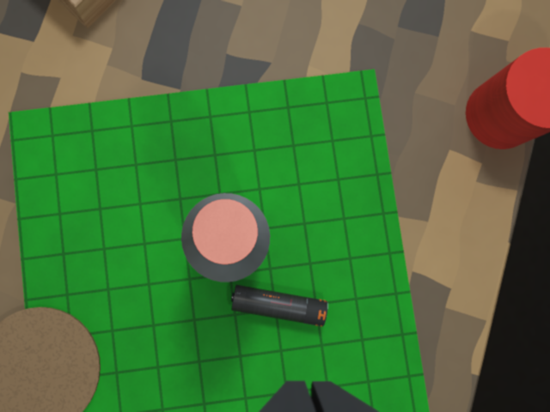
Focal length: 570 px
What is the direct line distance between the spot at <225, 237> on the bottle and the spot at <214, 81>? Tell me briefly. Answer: Roughly 197 mm.
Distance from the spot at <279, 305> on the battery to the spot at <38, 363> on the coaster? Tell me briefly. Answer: About 172 mm.
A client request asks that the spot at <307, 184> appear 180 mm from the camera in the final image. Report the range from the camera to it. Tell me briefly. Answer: That's 419 mm.
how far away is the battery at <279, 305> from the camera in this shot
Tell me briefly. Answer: Roughly 389 mm.
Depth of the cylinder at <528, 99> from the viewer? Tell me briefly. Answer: Estimated at 374 mm.
